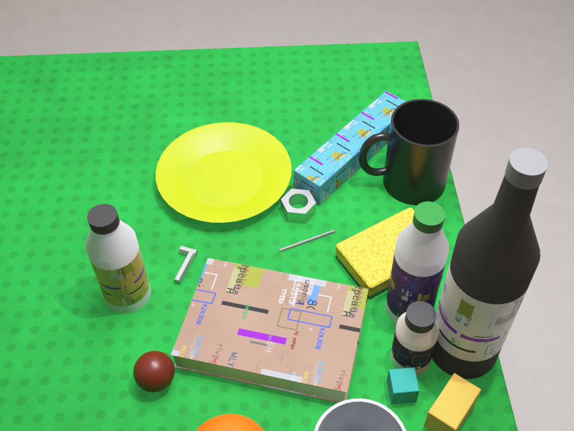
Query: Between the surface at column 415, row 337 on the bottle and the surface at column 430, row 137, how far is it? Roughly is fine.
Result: About 31 centimetres.
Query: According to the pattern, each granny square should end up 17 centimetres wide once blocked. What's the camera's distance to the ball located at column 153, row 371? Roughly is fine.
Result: About 76 centimetres.
